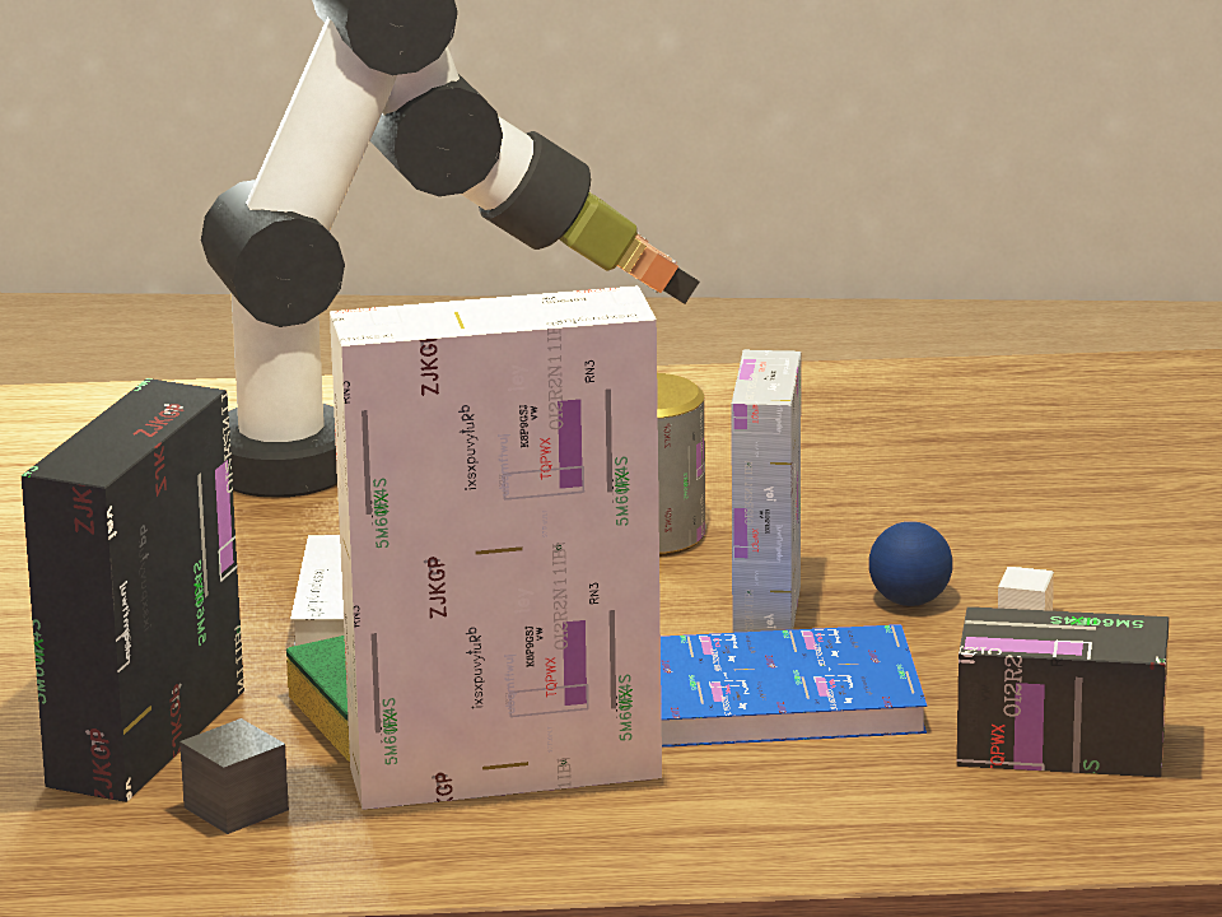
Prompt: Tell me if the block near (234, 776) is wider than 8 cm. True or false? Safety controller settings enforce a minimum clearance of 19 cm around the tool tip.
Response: False.

